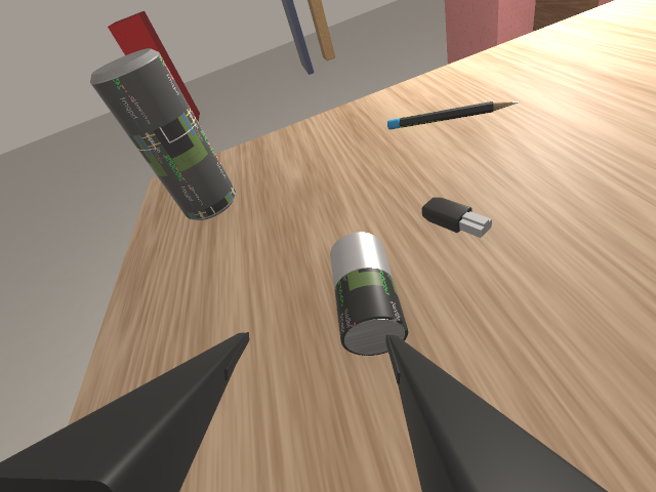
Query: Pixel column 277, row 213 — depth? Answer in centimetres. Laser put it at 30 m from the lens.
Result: I think there's been a mix-up: it looks like 30 cm, not 30 m.
